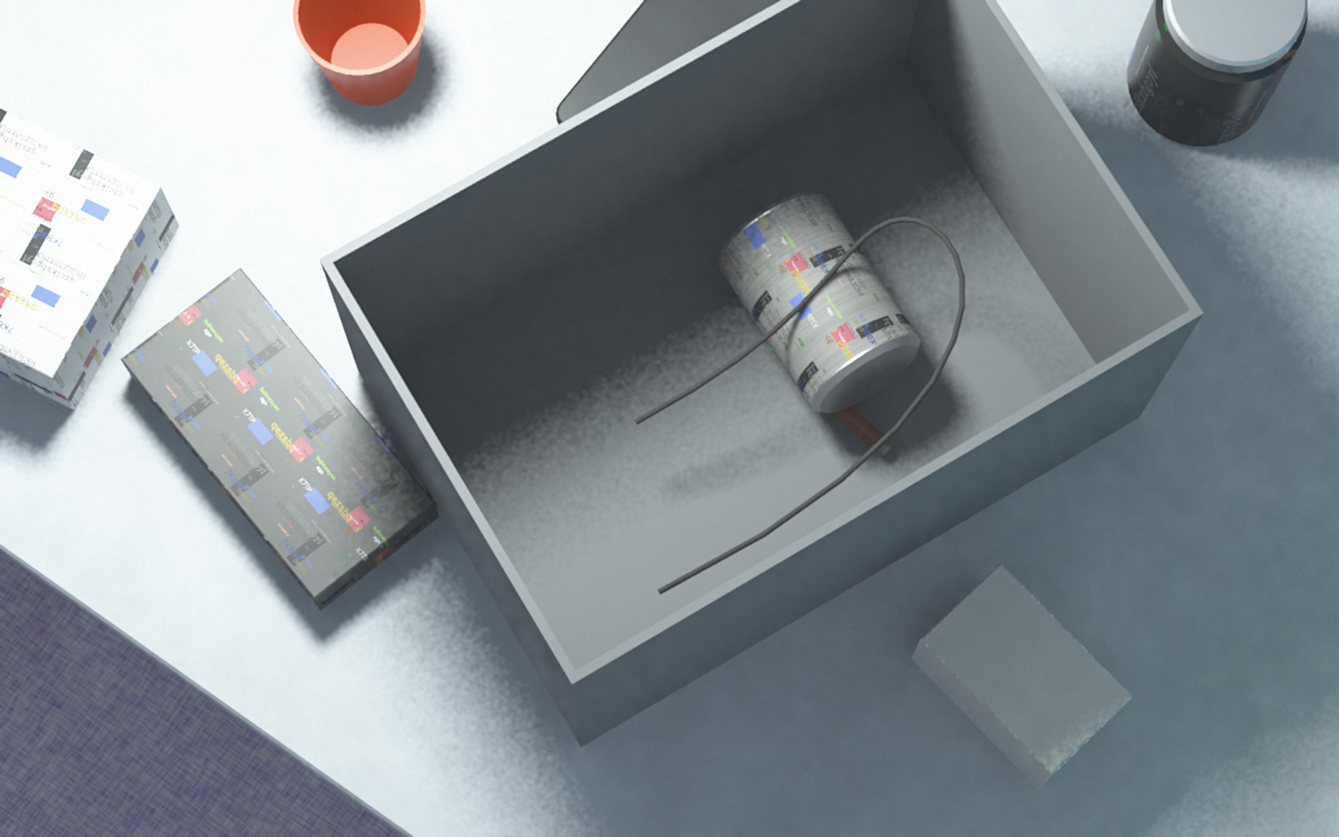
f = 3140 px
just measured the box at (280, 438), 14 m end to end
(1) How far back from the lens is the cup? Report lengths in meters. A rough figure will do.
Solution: Roughly 1.9 m.
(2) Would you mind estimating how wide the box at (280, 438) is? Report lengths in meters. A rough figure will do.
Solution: Somewhere near 0.1 m.
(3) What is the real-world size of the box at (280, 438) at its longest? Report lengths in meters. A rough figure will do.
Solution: I think there's been a mix-up: it looks like 0.2 m, not 14 m.
